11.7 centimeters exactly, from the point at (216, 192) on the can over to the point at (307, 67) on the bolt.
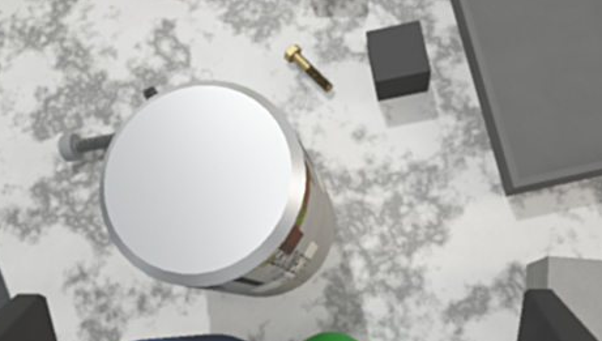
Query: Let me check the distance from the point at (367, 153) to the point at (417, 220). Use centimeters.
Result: About 3.7 centimeters.
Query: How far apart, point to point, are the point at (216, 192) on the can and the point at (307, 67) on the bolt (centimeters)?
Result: 11.7 centimeters.
